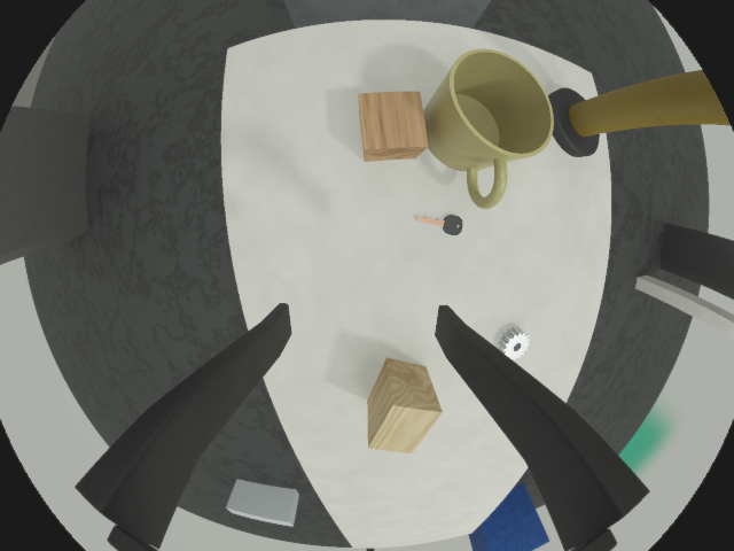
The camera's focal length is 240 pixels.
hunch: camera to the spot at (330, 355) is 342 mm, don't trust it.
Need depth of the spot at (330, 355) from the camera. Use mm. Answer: approximately 264 mm
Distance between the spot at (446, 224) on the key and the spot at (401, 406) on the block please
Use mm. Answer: approximately 173 mm
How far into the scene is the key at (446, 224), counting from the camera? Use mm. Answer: approximately 223 mm
